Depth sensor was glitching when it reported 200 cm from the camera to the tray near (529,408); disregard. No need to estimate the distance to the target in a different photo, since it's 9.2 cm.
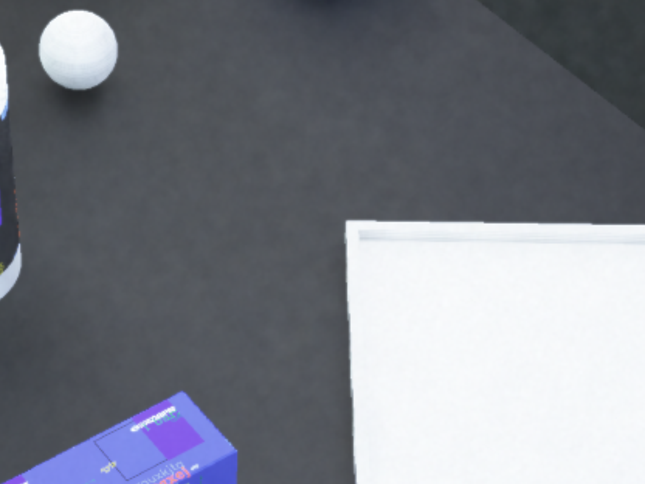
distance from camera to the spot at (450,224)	105.8 cm
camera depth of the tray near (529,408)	98.7 cm
